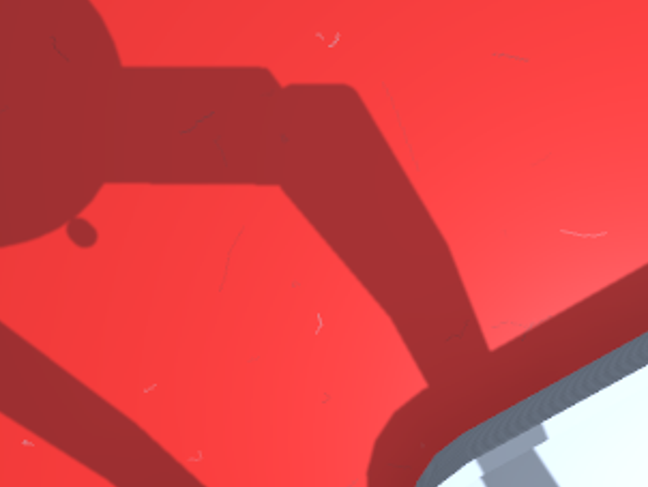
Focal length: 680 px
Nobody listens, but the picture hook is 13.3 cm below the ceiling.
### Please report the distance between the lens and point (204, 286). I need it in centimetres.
16.4

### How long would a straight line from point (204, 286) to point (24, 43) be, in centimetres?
6.8

